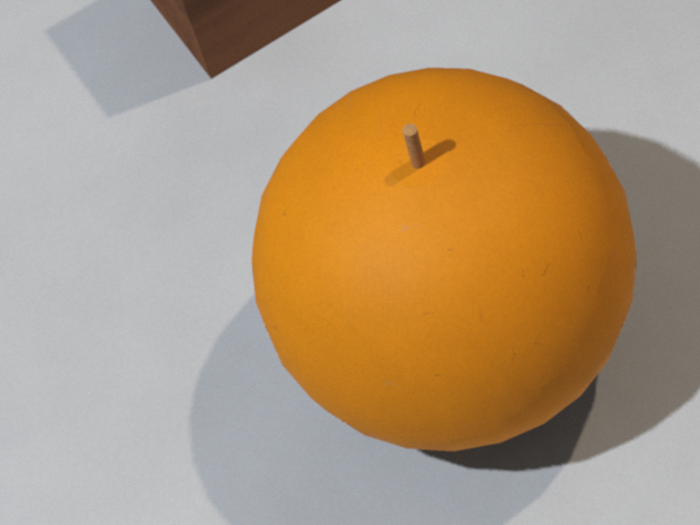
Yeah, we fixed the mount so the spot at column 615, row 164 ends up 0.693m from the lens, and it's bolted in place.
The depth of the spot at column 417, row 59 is 0.722m.
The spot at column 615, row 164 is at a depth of 0.693m.
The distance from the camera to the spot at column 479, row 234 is 0.591m.
